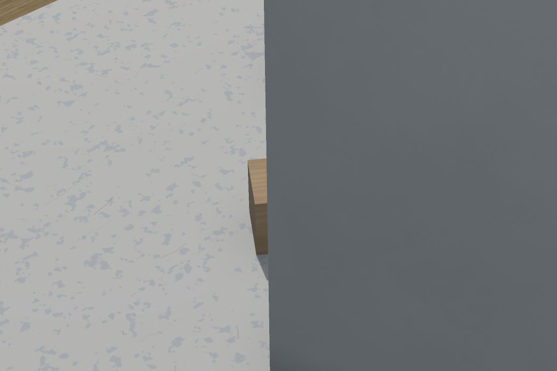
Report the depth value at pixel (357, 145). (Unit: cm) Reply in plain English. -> The scene depth at pixel (357, 145) is 44.8 centimetres.
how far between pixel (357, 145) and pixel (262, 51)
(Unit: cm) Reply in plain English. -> From pixel (357, 145) to pixel (262, 51) it is 37.9 centimetres.
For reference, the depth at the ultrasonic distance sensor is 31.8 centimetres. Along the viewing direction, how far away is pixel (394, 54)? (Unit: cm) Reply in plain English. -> In camera coordinates, pixel (394, 54) has a depth of 40.5 centimetres.
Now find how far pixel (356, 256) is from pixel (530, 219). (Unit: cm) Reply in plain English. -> A straight line from pixel (530, 219) to pixel (356, 256) would be 10.1 centimetres long.
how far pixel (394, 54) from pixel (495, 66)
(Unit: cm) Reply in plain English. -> From pixel (394, 54) to pixel (495, 66) it is 4.1 centimetres.
